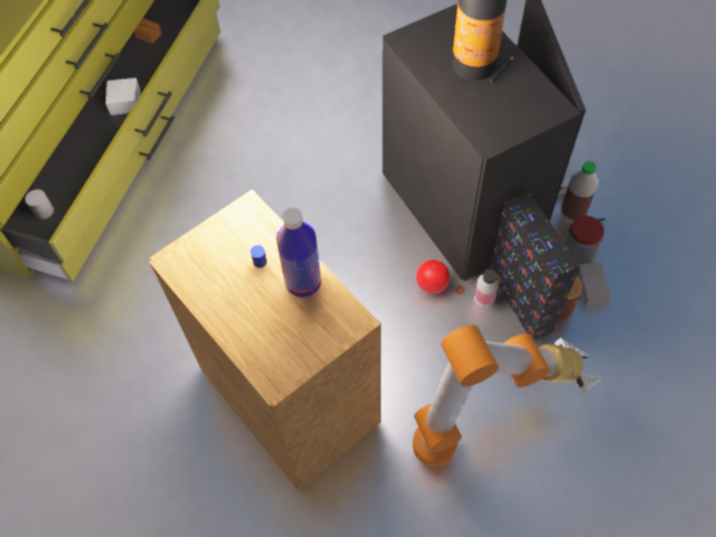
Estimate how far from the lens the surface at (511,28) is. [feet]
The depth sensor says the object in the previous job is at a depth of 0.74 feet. Roughly 7.6 feet from the viewpoint.
